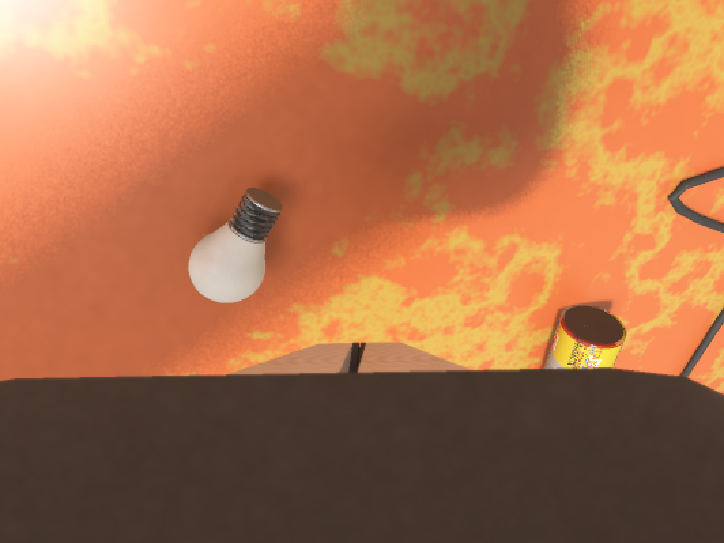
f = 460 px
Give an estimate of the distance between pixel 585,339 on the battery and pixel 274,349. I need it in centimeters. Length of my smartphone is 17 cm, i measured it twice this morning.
Around 15.5 cm
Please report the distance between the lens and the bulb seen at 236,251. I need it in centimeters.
Around 15.8 cm
